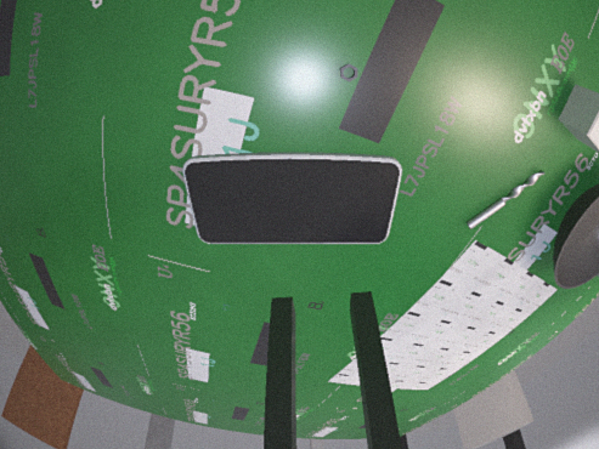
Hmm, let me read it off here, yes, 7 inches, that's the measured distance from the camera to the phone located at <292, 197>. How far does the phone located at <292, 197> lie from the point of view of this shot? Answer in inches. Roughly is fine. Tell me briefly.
It's 7 inches, as stated.
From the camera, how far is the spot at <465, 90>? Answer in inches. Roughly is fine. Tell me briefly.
Depth: 5 inches.
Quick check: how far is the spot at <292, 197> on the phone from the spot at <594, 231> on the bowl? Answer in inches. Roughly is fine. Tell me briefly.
13 inches
